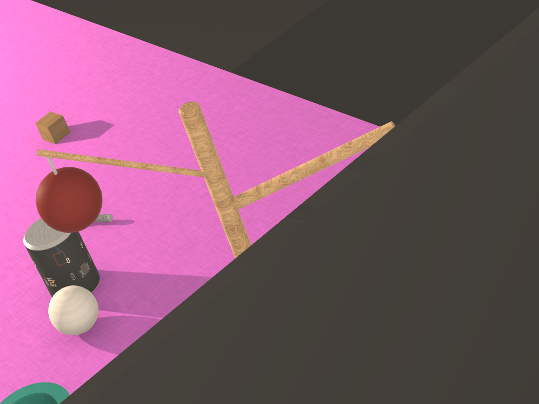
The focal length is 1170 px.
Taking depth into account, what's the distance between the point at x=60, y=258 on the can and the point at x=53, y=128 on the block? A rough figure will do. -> It comes to 44 centimetres.
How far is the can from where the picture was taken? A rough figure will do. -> About 159 centimetres from the camera.
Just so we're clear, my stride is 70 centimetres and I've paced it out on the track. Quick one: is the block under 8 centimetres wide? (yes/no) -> yes
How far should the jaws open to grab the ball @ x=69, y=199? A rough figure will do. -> Around 6 centimetres, I'd say.
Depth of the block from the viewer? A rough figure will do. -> About 197 centimetres from the camera.
